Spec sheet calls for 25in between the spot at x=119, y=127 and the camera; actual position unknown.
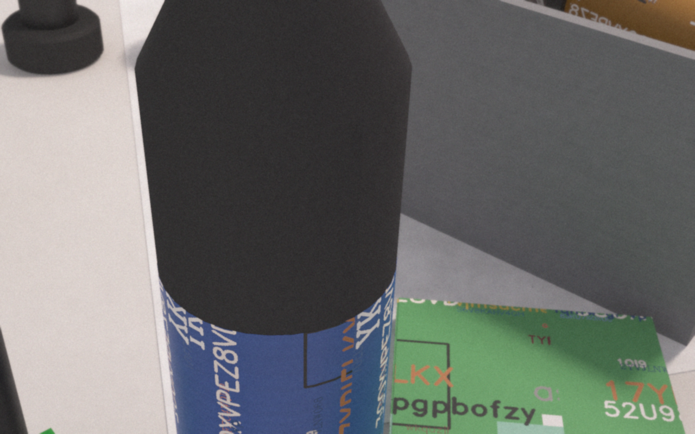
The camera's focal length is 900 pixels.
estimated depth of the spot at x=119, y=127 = 28in
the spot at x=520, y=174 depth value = 21.5in
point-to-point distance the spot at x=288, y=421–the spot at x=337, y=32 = 5.6in
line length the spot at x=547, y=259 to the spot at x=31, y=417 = 12.3in
